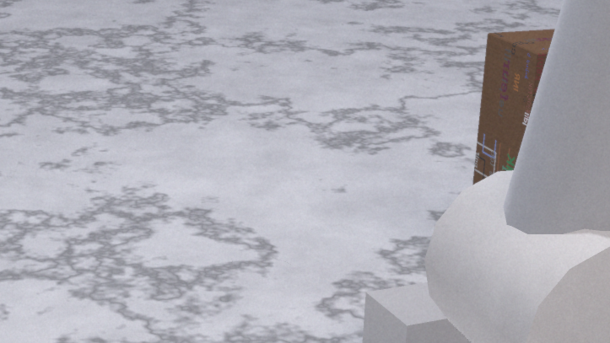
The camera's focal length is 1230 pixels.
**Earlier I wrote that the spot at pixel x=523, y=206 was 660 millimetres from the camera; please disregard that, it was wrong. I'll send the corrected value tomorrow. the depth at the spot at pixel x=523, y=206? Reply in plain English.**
I'd estimate 558 millimetres.

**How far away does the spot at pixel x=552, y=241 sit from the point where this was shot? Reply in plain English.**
It's 543 millimetres away.

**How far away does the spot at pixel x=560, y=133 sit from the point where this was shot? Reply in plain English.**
Around 542 millimetres.

